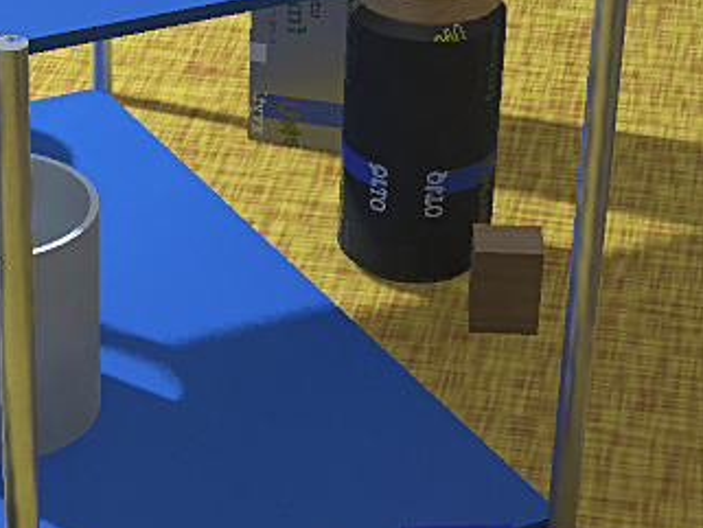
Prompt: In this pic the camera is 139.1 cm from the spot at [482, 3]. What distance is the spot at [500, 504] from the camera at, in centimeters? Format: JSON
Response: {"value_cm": 127.4}

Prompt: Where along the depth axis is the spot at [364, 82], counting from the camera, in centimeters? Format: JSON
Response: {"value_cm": 141.2}

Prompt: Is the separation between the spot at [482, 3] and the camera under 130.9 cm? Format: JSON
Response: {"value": false}

